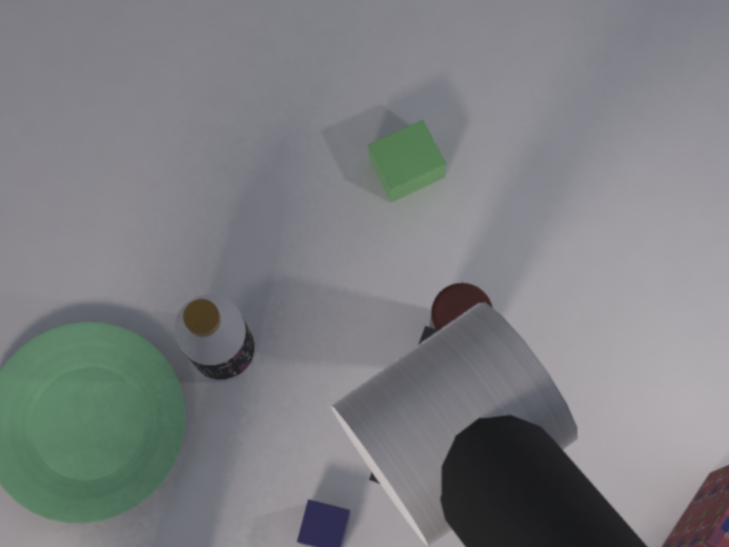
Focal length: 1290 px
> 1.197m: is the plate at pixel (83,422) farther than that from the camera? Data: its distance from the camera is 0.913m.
no
